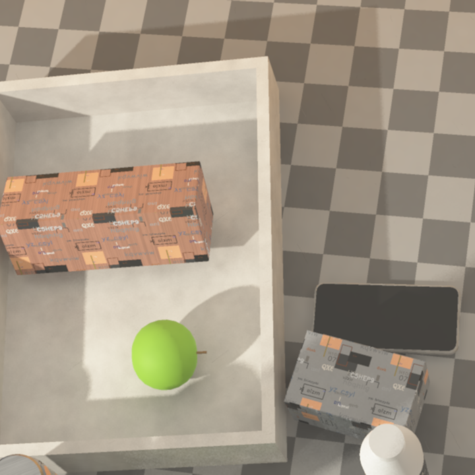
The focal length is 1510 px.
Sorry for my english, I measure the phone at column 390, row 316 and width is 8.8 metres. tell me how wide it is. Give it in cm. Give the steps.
8.8 metres can't be right, so I'll go by the picture.
Distance ≈ 146.9 cm
Opposite edges: (384, 350), (387, 284)
Size in the image = √((387 − 384)² + (350 − 284)²) = 66 px
Actual size = distance × size in the image / focal length = 146.9 × 66 / 1510 = 6.4 cm
